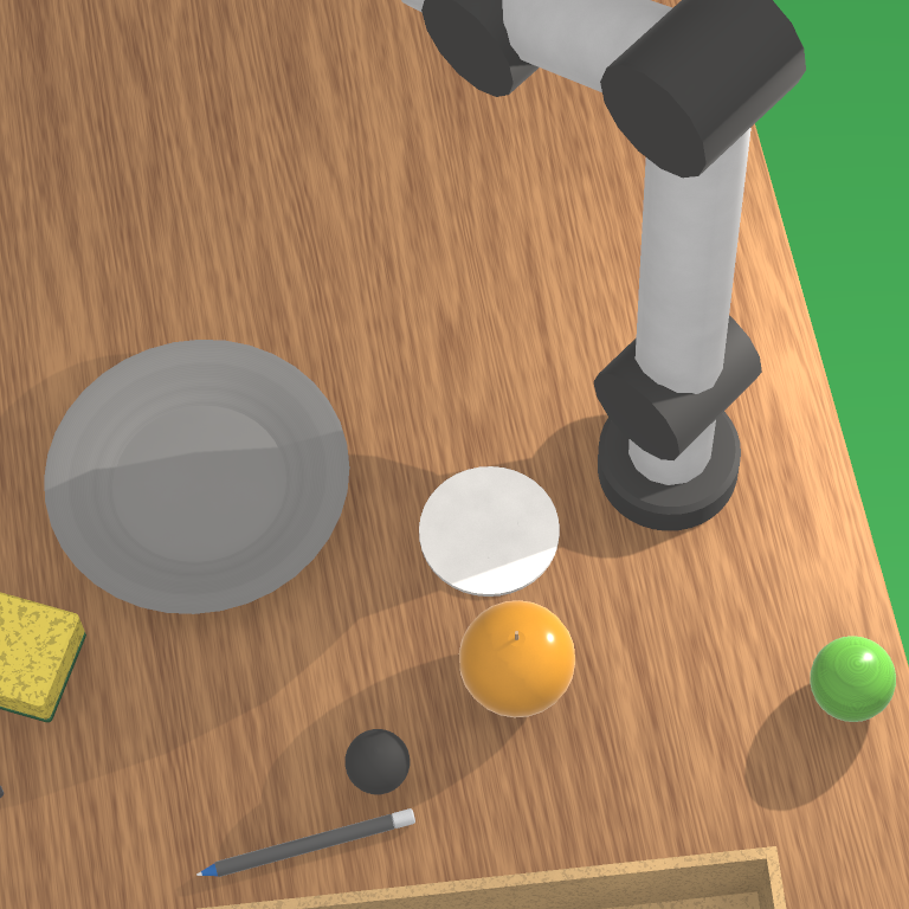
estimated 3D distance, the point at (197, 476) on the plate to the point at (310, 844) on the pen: 0.3 meters.
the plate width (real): 0.2 meters.
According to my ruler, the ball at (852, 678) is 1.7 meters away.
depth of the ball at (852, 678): 1.7 meters.
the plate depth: 1.8 meters.
